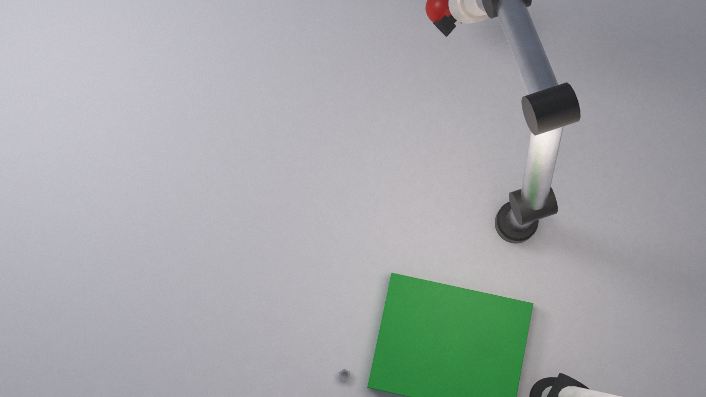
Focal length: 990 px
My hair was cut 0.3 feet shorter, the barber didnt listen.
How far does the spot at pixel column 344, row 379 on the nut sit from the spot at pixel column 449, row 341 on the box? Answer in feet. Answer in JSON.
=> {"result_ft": 0.6}
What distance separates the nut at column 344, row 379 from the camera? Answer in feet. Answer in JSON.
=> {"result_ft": 5.6}
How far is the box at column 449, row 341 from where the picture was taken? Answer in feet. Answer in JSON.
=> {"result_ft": 5.6}
